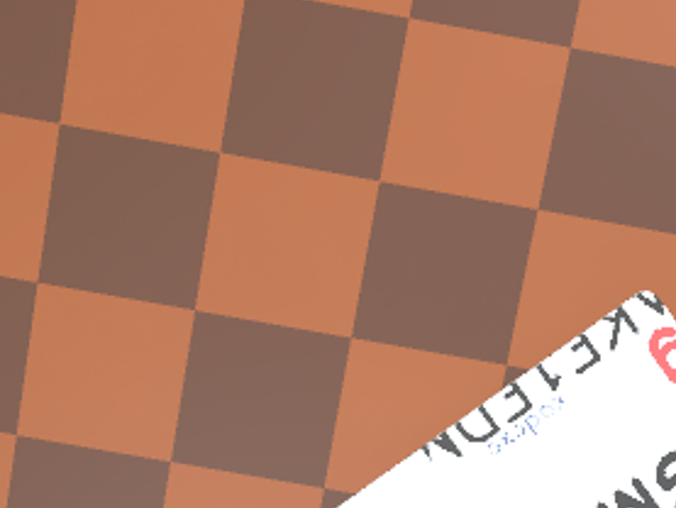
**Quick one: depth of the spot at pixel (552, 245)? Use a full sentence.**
Relative to the camera, the spot at pixel (552, 245) sits at a depth of 207 mm.

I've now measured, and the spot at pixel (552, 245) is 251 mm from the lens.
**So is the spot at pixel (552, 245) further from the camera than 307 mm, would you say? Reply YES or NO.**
NO

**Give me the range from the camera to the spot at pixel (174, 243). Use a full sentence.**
The spot at pixel (174, 243) is at a depth of 253 mm.

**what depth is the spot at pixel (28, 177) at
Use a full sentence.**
The spot at pixel (28, 177) is at a depth of 252 mm.

